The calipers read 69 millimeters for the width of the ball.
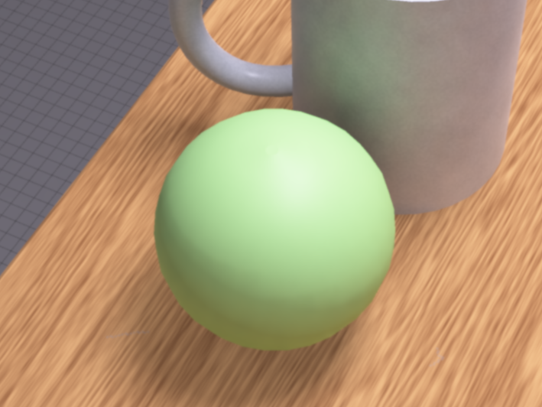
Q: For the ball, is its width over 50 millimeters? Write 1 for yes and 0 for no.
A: 1
